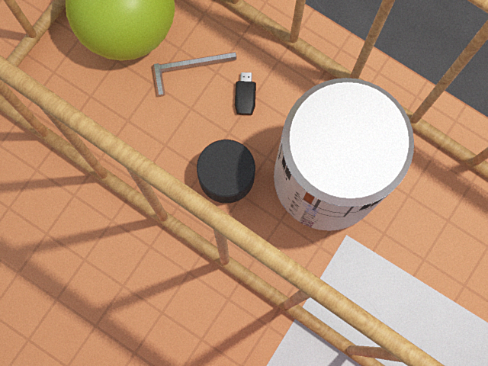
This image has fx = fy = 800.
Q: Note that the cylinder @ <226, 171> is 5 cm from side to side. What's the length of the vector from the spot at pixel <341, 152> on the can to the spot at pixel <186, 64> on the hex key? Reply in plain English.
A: 21.9 cm
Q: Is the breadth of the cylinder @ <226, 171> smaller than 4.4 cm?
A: No
